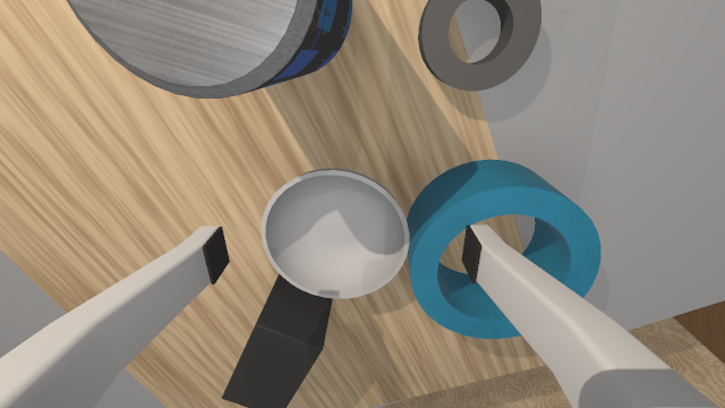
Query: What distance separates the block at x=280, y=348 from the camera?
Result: 21 centimetres
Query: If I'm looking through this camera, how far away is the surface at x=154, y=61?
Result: 9.2 centimetres
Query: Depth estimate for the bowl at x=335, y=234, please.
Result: 23.6 centimetres
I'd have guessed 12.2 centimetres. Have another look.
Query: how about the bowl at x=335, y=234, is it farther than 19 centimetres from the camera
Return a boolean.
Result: true
